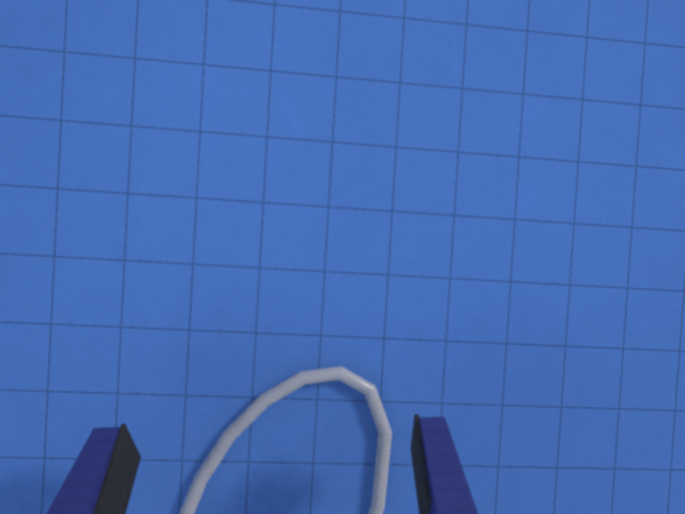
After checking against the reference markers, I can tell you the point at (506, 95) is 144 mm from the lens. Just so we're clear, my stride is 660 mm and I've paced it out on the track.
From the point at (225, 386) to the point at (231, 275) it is 28 mm.
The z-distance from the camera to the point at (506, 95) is 144 mm.
